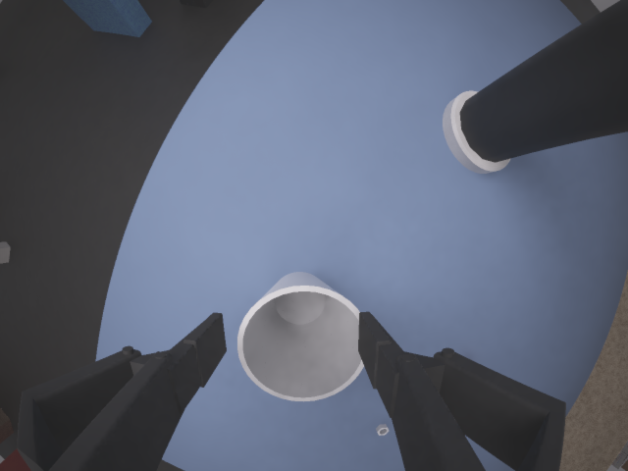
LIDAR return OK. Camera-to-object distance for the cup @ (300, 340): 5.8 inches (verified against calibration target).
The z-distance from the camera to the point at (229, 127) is 6.3 inches.
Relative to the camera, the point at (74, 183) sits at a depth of 21.9 inches.
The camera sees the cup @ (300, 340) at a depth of 5.8 inches.
